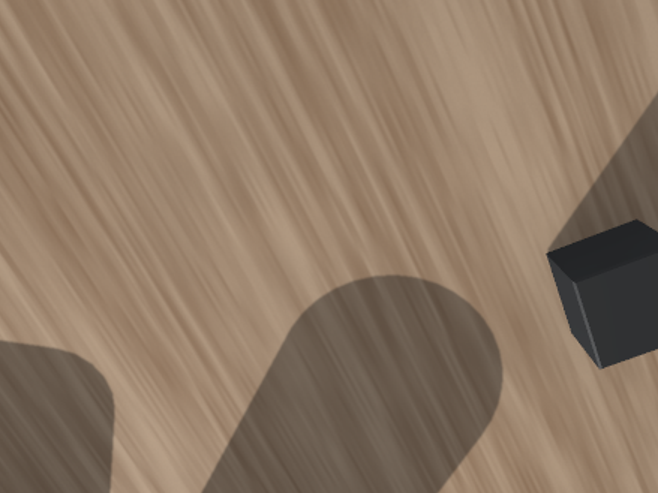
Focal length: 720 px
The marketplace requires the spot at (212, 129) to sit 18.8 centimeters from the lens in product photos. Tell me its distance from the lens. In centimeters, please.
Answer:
23.4 centimeters, roughly.
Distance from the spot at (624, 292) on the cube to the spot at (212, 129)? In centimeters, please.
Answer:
Somewhere around 13.7 centimeters.
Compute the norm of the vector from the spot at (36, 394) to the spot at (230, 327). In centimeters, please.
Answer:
Roughly 7.6 centimeters.
